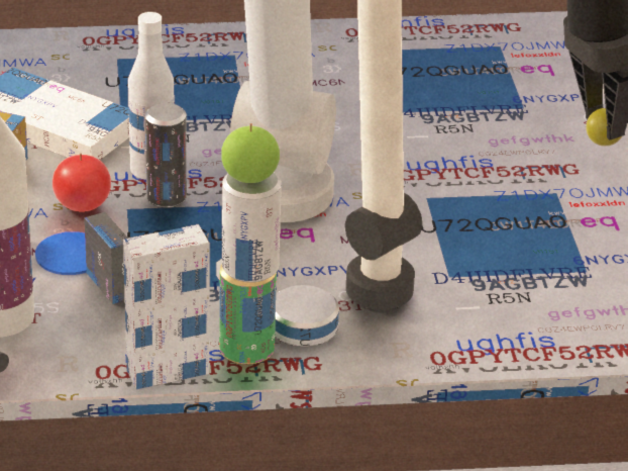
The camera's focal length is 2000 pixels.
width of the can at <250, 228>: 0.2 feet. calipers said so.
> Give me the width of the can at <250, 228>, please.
0.2 feet
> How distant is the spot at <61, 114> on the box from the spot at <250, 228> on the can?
1.9 feet
